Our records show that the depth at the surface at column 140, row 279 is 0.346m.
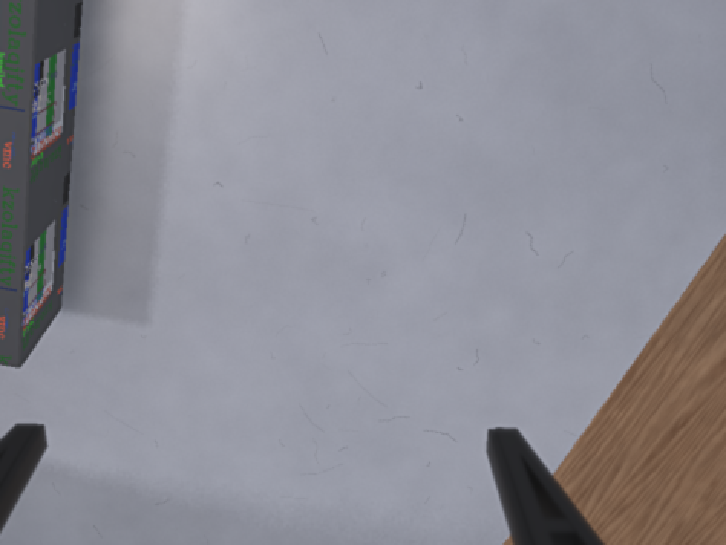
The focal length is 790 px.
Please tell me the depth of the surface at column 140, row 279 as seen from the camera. 0.346m.
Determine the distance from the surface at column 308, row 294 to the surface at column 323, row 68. 0.101m.
